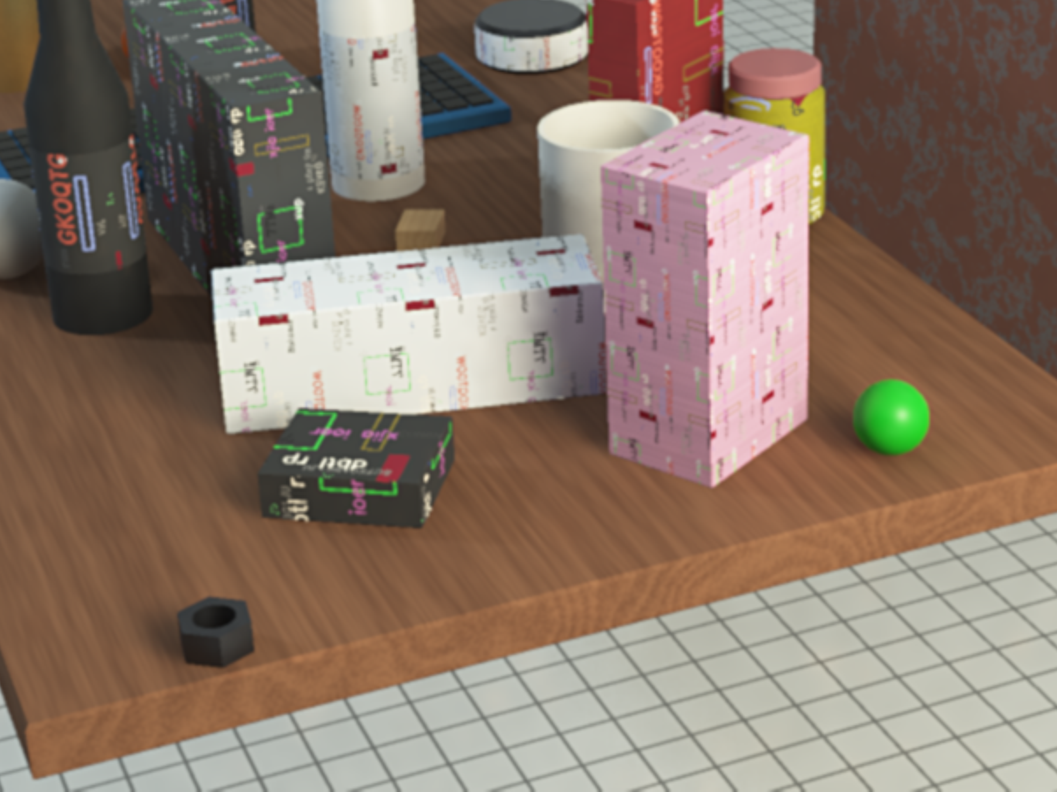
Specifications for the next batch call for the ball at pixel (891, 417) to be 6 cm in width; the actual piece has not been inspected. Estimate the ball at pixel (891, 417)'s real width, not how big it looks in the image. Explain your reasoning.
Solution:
Distance from the camera ≈ 127.7 cm
Opposite edges: (864, 391), (917, 444)
Apparent size = √((917 - 864)² + (444 - 391)²) = 75 px
Focal length ≈ 2460 px
Real size = distance from the camera · apparent size / focal length = 127.7 · 75 / 2460 = 3.9 cm
